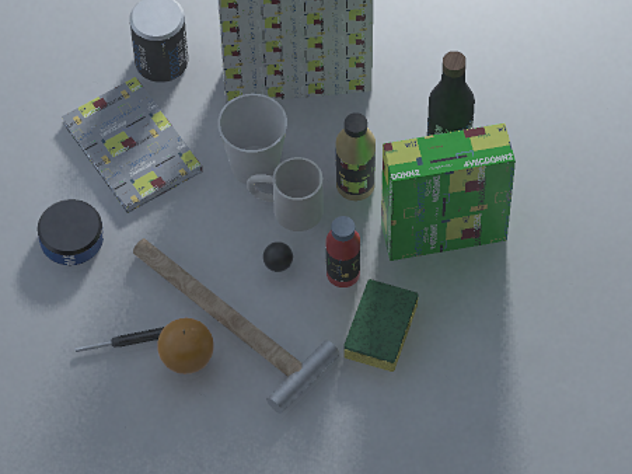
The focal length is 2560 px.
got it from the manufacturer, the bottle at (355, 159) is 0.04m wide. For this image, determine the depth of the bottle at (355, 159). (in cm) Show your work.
Actual size = 4.0 cm (from the question)
Opposite edges: (337, 156), (374, 156)
Size in pixels = 374 - 337 = 37 px
Distance = focal length · actual size / size in pixels = 2560 · 4.0 / 37 = 276.8 cm
